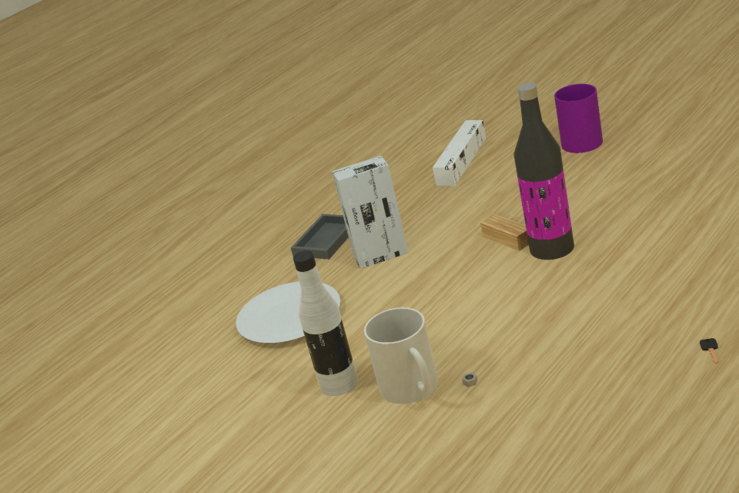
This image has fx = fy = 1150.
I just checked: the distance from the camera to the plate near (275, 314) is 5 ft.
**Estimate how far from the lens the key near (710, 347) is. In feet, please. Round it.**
approximately 4 ft

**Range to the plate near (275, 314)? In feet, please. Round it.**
5 ft

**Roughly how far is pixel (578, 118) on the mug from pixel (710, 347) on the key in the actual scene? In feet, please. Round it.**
approximately 2 ft

